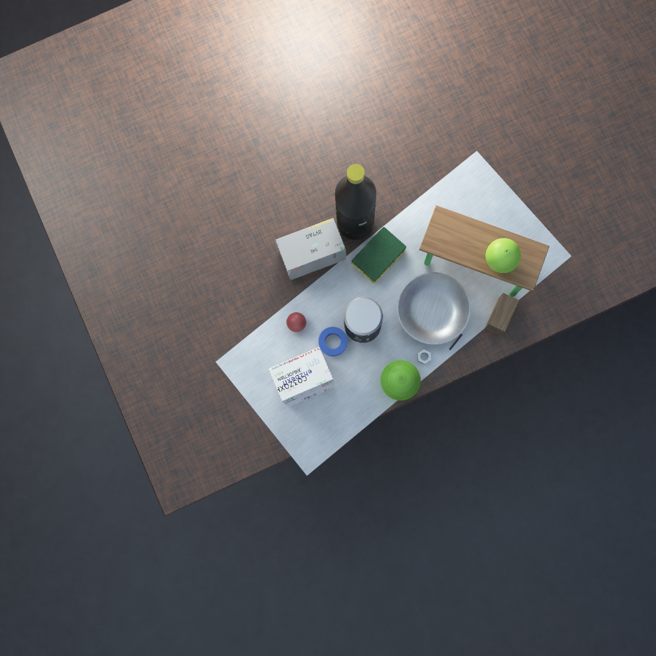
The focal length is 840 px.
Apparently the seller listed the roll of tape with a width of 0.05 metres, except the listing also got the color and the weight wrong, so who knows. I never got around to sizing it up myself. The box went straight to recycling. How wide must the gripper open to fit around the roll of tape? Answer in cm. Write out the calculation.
Depth ≈ 167.1 cm
Edge pixels: (318, 341), (346, 341)
Span in pixels = 346 - 318 = 28 px
Actual span = depth · span in pixels / focal length = 167.1 · 28 / 840 = 5.6 cm
